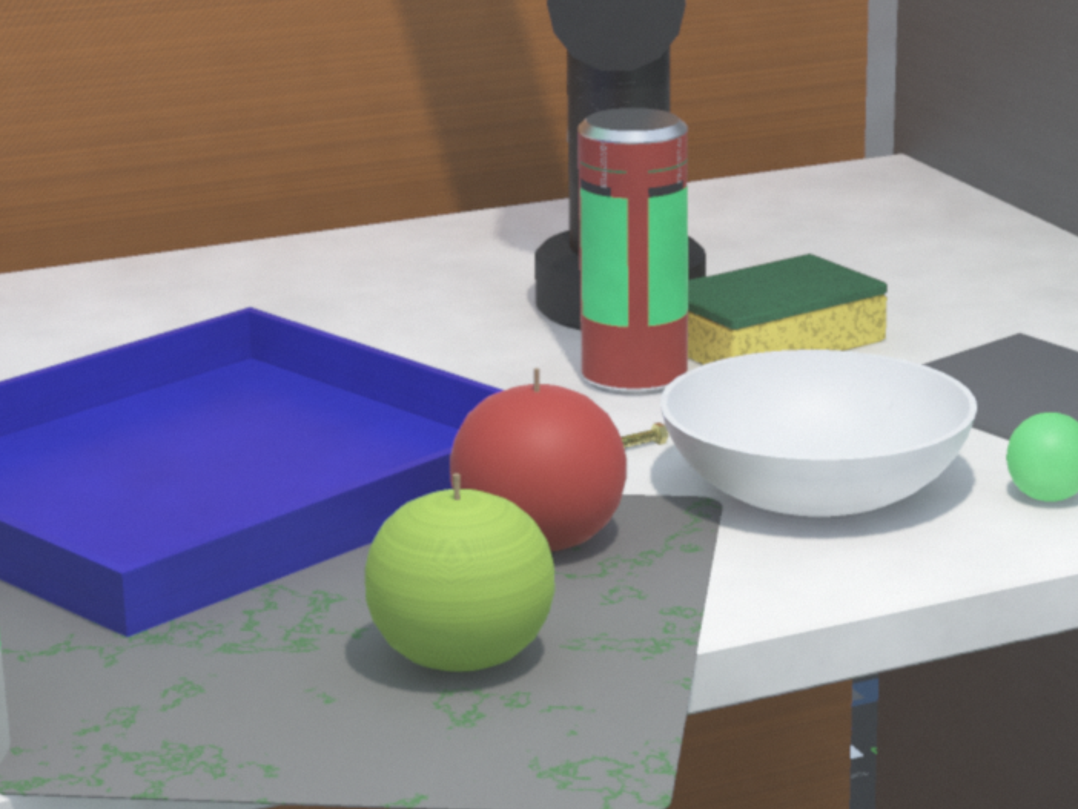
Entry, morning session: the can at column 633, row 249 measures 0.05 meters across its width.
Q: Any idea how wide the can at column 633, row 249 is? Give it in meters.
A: 0.05 meters
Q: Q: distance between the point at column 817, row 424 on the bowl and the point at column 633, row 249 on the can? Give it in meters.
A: 0.13 meters
